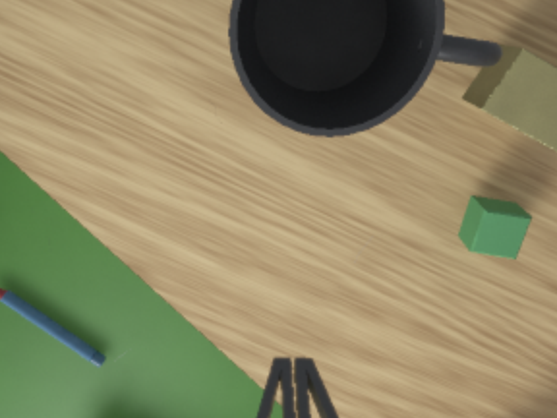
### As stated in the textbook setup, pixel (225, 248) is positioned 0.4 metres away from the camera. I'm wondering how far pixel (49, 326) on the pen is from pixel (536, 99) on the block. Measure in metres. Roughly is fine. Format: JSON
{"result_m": 0.38}

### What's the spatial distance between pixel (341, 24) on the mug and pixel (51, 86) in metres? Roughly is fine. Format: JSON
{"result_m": 0.2}

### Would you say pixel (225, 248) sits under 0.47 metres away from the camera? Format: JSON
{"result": true}

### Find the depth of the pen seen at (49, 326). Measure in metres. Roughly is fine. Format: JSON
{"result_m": 0.42}

